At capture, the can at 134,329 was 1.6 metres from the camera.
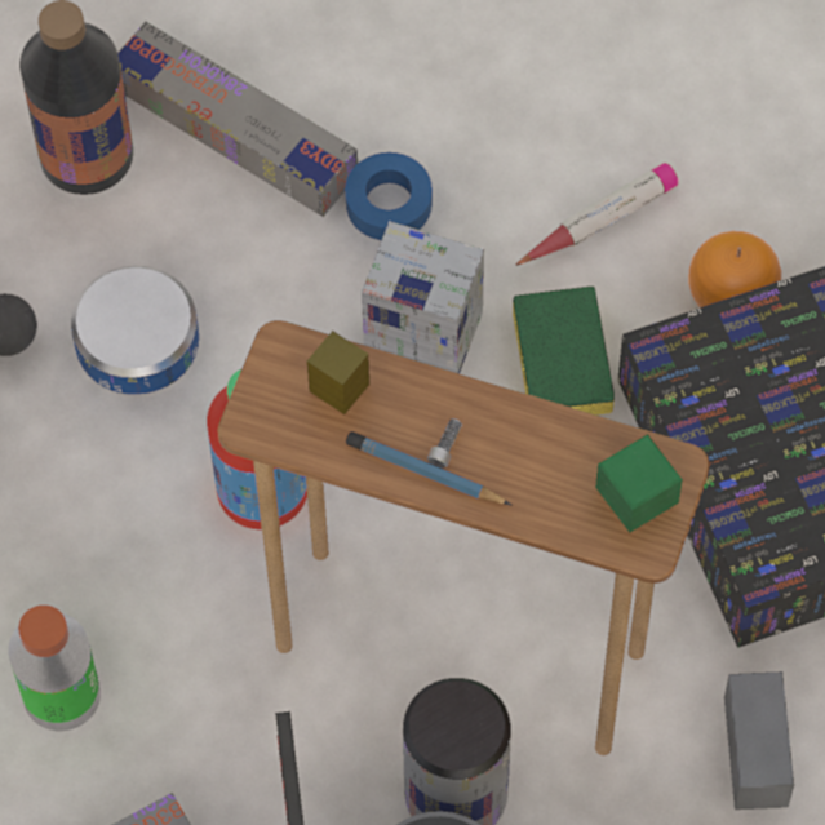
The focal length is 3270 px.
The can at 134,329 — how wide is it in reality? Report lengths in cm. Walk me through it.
Distance from the camera: about 160.0 cm (from the question)
Opposite edges: (74, 340), (196, 320)
Apparent size = sqrt((196 - 74)^2 + (340 - 320)^2) = 124 px
Physical size = distance from the camera * apparent size / focal length = 160.0 * 124 / 3270 = 6.1 cm
